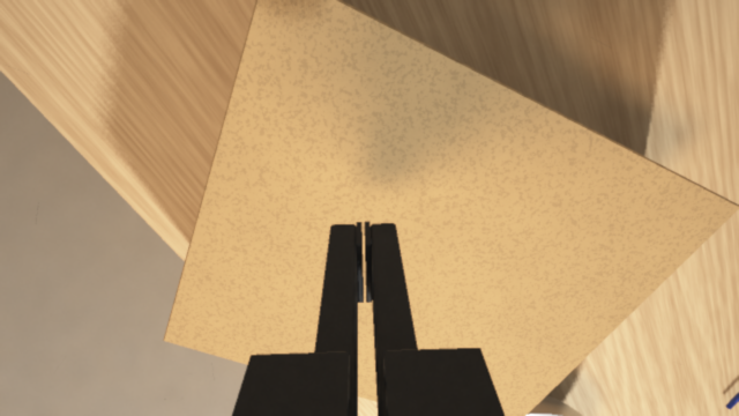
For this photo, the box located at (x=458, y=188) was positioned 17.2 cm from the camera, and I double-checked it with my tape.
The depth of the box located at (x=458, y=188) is 17.2 cm.
